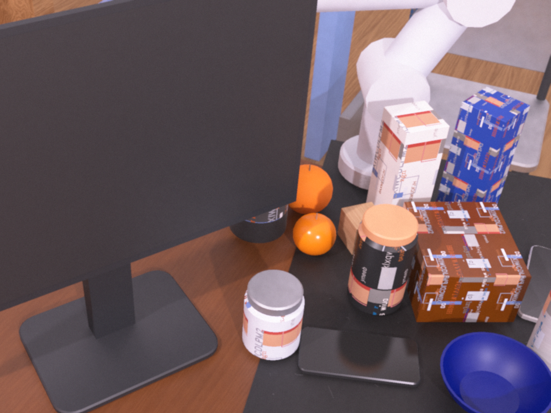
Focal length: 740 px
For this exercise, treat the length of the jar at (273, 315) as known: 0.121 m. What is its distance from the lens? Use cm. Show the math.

Physical size = 12.1 cm (from the question)
Opposite edges: (269, 359), (276, 270)
Size in pixels = √((276 - 269)² + (359 - 270)²) = 89 px
Distance from the camera = focal length × physical size / size in pixels = 740 × 12.1 / 89 = 100.6 cm
